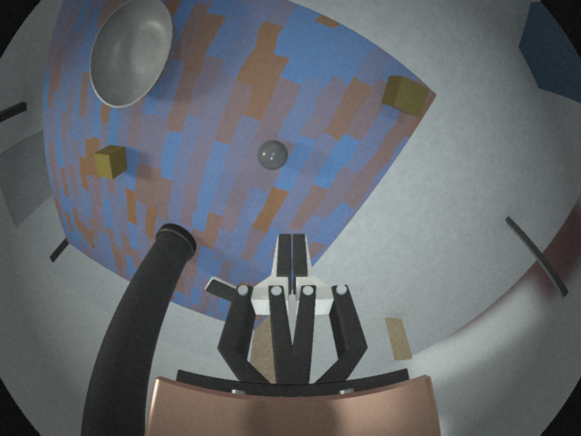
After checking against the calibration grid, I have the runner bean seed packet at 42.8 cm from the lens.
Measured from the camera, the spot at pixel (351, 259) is 144.8 cm away.
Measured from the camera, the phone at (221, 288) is 45.5 cm away.
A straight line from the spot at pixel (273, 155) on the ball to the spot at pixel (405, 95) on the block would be 17.8 cm long.
